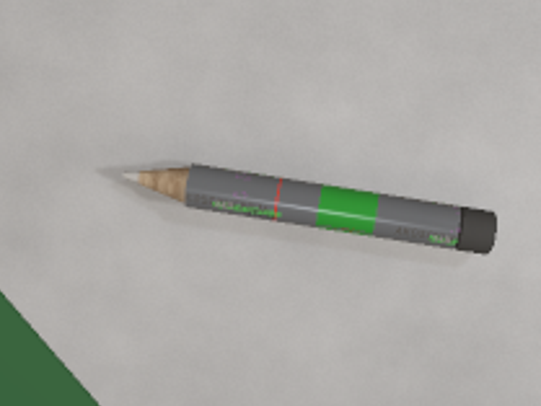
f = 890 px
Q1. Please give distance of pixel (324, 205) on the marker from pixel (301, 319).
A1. approx 48 mm

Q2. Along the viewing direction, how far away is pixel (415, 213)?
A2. Approximately 256 mm.

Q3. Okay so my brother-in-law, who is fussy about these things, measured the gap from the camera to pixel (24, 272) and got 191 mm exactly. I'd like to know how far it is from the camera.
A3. 191 mm from the camera.

